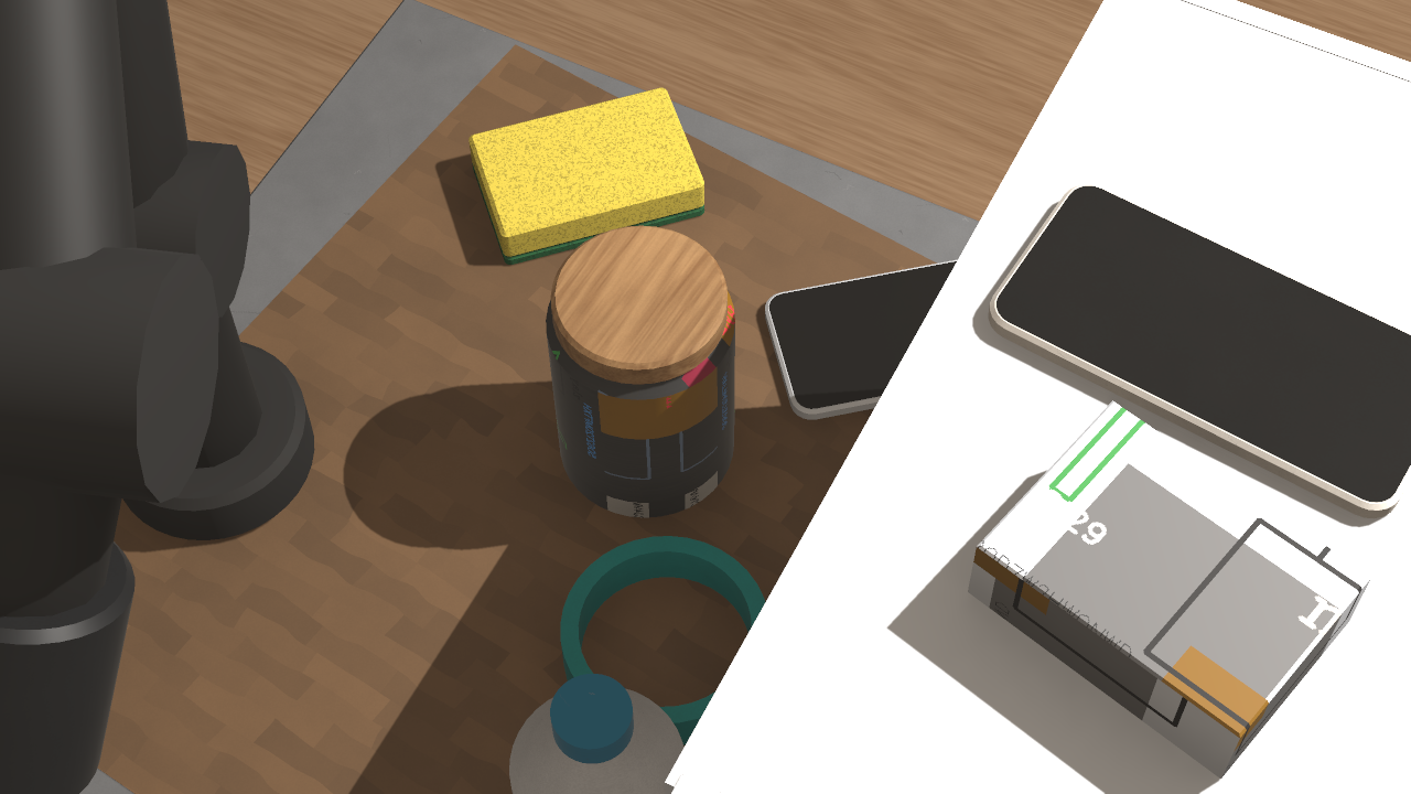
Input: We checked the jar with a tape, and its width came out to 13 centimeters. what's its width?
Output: 13 centimeters
